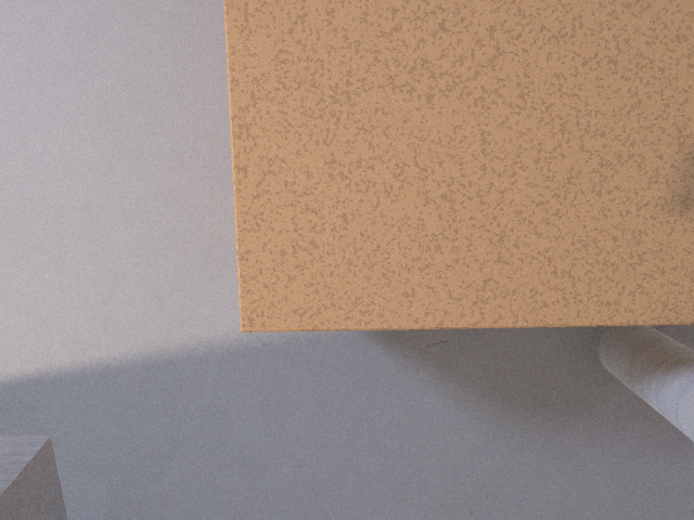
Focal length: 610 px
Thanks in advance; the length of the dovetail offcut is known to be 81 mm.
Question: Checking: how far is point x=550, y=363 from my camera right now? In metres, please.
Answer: Approximately 0.295m.

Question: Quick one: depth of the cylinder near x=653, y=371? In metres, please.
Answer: Approximately 0.242m.

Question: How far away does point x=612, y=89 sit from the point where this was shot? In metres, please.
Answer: Approximately 0.182m.

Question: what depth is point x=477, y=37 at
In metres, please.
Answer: Approximately 0.18m.

